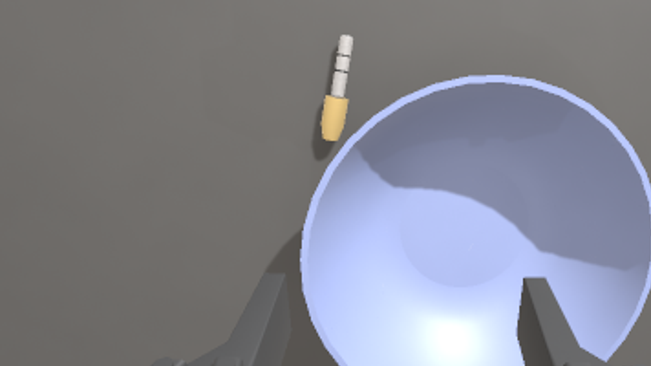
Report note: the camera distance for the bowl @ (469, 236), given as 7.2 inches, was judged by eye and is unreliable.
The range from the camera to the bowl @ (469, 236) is 10.1 inches.
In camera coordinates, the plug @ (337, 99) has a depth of 9.2 inches.
